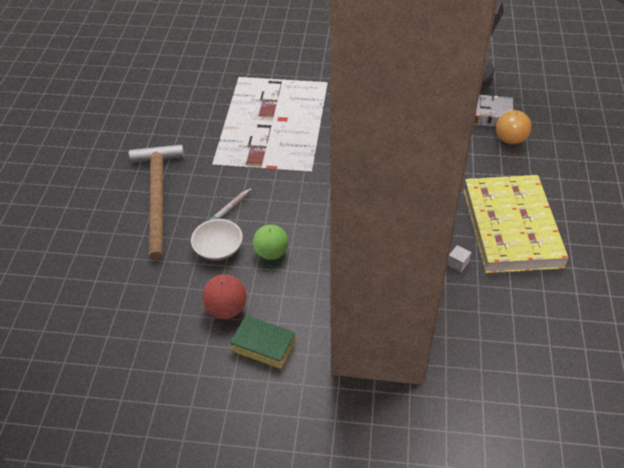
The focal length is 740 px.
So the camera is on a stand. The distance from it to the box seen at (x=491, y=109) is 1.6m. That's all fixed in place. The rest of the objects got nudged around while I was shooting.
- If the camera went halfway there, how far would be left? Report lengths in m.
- 0.8m
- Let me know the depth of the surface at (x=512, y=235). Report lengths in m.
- Roughly 1.361m
